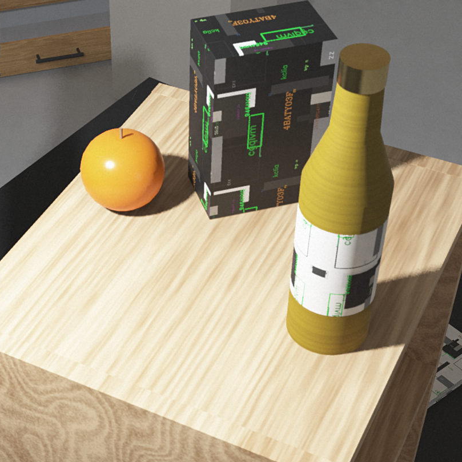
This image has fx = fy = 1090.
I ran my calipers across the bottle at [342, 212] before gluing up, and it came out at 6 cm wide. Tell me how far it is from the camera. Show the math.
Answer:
Actual size ≈ 6.0 cm (your figure)
Edges: (299, 191), (390, 206)
Apparent size = sqrt((390 - 299)^2 + (206 - 191)^2) = 92 px
Distance = focal length * actual size / apparent size = 1090 * 6.0 / 92 = 71.1 cm
